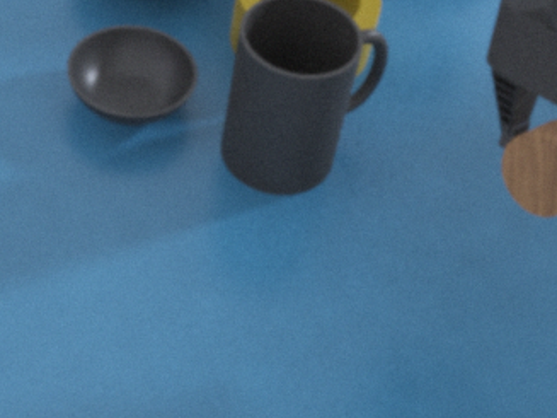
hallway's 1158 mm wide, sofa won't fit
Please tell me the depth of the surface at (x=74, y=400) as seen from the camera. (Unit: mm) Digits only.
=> 813
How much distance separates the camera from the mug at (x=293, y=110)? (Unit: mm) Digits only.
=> 879
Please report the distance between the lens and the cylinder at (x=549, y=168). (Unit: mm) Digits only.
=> 806
